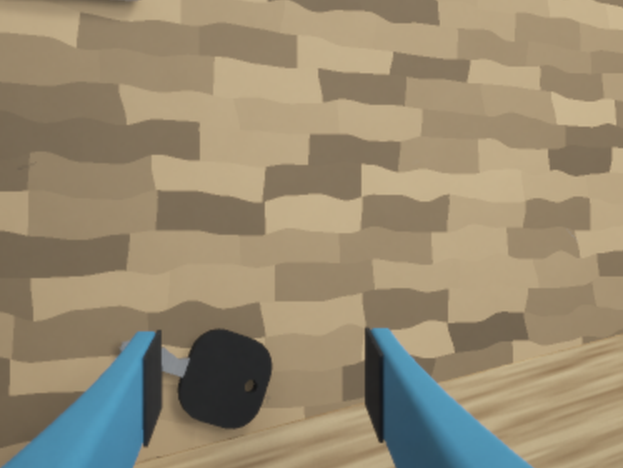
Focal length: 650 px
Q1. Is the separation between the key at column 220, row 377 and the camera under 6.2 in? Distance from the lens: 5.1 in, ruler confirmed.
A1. Yes.

